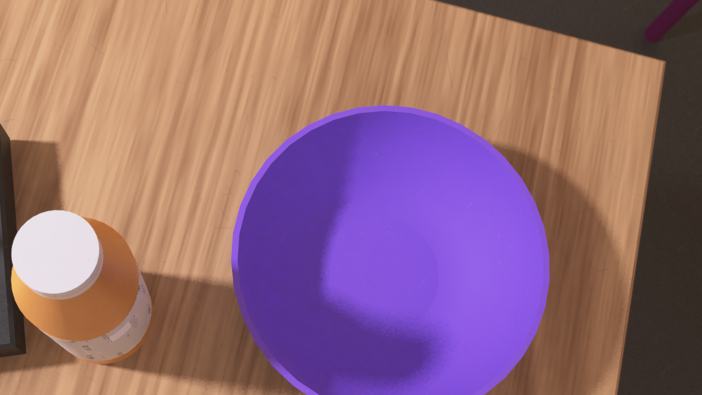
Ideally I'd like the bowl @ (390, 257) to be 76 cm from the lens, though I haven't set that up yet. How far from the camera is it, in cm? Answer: 51.8 cm.
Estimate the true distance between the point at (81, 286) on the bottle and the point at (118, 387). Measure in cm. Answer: 14.8 cm.
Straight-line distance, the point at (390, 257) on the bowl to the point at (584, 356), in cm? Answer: 11.3 cm.
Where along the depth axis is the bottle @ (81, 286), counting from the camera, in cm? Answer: 35.4 cm.
